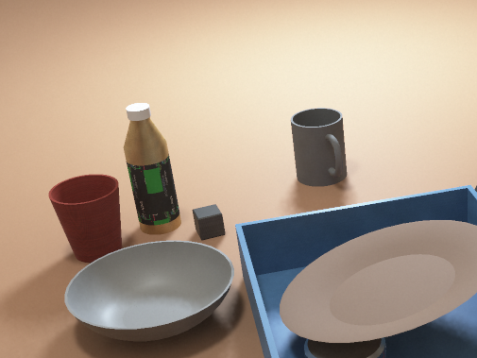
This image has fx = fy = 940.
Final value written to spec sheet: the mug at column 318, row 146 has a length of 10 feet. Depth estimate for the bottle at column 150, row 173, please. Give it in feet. Roughly 4 feet.
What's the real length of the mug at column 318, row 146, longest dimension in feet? I think there's been a mix-up: it looks like 0.4 feet, not 10 feet.
